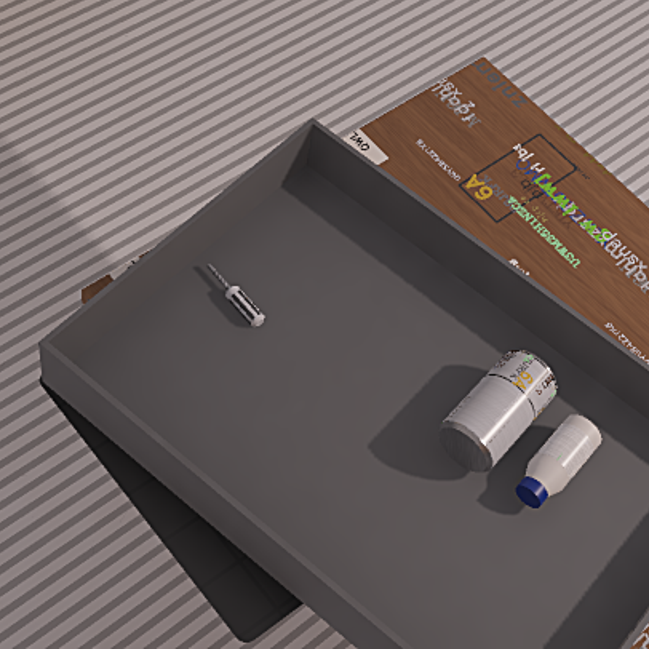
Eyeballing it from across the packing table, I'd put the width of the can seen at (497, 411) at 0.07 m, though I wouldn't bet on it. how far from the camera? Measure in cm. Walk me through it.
Real span ~ 6.3 cm
Endpoints: (475, 389), (522, 432)
Apparent span = sqrt((522 - 475)**2 + (432 - 389)**2) = 64 px
Focal length ~ 1400 px
Depth = focal length * real span / apparent span = 1400 * 6.3 / 64 = 137.8 cm
